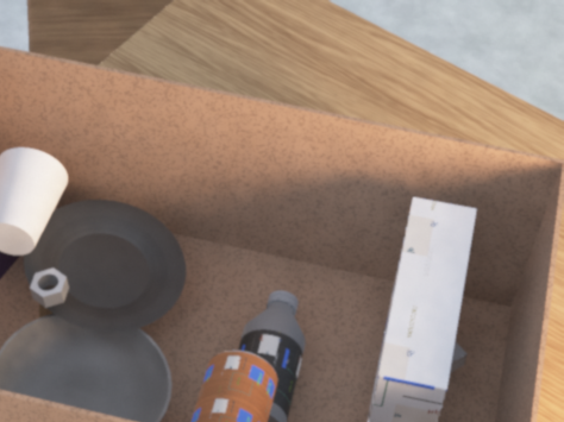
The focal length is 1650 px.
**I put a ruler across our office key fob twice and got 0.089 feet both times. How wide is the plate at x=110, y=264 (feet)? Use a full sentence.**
The width across the plate at x=110, y=264 works out to 0.5 feet.

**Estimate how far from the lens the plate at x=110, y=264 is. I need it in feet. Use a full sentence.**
The distance from the camera to the plate at x=110, y=264 is 5.5 feet.

